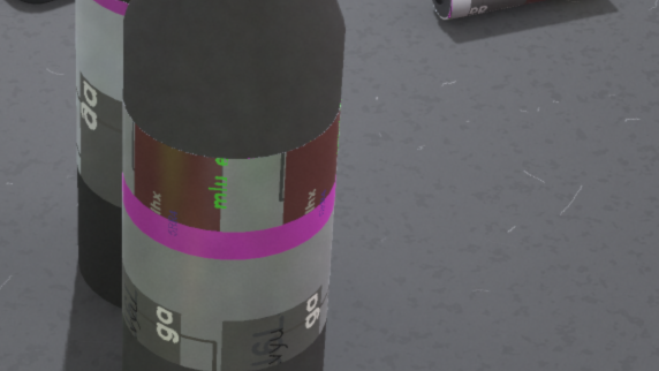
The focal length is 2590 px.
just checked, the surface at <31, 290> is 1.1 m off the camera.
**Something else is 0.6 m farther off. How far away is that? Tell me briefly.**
Going by the figure you gave, it's 1.7 m.

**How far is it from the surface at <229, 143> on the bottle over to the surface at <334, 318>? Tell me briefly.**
Straight line: 0.194 m.

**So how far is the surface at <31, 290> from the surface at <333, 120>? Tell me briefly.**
It comes to 0.213 m.

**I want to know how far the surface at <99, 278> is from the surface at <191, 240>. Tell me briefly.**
Straight line: 0.155 m.

